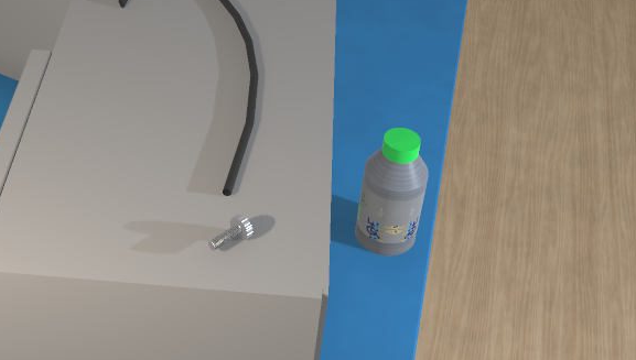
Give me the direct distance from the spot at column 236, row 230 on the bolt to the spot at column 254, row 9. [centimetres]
About 24 centimeters.
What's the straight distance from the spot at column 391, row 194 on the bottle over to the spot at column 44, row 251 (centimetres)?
About 36.3 centimeters.
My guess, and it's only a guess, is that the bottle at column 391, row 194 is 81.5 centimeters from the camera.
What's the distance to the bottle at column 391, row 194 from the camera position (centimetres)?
About 89.2 centimeters.
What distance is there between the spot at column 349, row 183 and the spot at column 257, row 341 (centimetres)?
About 40.4 centimeters.
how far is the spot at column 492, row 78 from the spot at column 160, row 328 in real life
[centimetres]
About 206.1 centimeters.
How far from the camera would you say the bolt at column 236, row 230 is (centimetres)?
About 61.1 centimeters.
